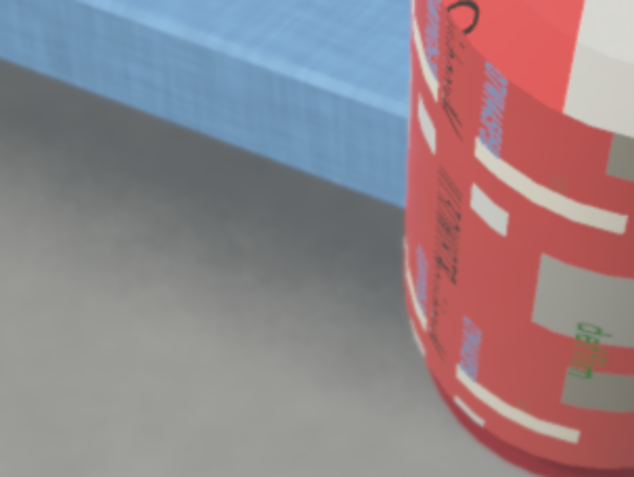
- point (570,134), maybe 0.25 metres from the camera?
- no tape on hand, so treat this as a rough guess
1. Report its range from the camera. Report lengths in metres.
0.314 metres
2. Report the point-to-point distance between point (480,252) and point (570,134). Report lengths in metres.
0.052 metres
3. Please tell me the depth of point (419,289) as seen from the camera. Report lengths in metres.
0.409 metres
